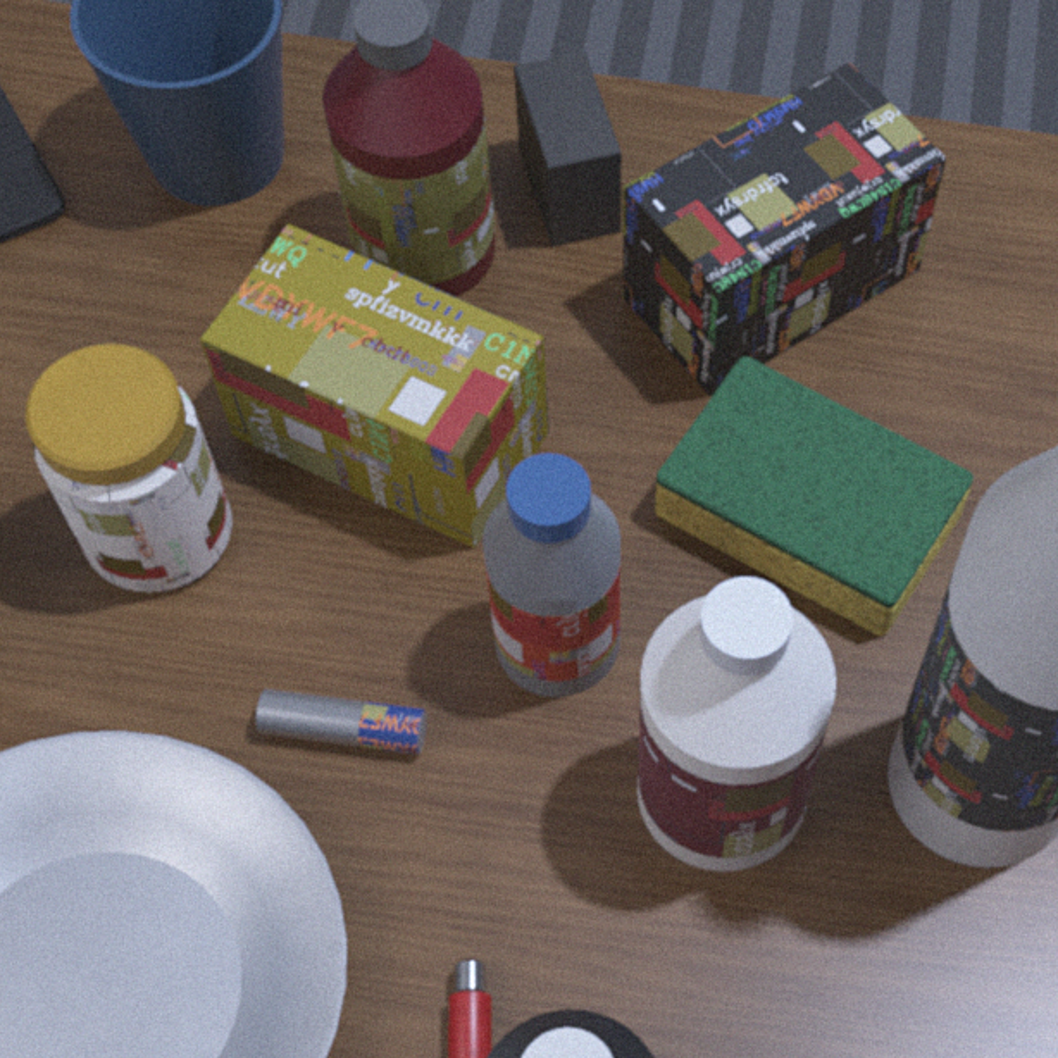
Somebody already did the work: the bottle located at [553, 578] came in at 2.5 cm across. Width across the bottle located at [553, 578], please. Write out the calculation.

True size ≈ 2.5 cm, as given
No estimate is needed, so the answer is 2.5 cm.
